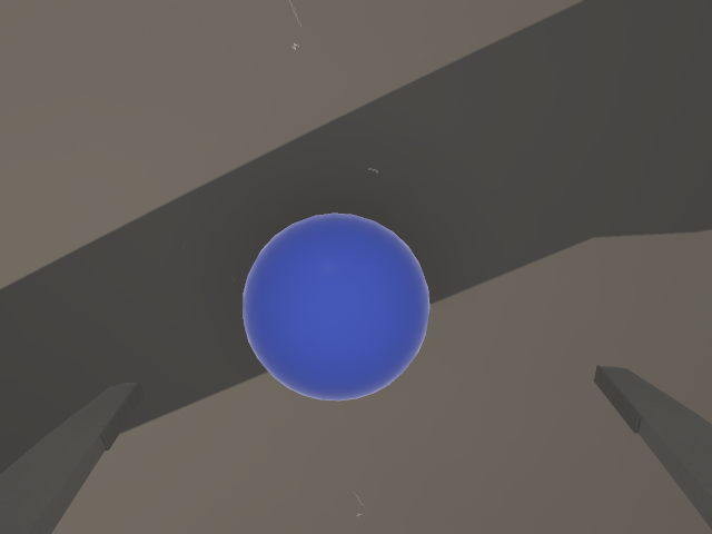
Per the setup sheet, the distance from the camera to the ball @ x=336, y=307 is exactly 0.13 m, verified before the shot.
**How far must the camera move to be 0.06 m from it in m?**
0.07 m

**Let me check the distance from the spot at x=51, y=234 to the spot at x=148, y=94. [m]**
0.069 m

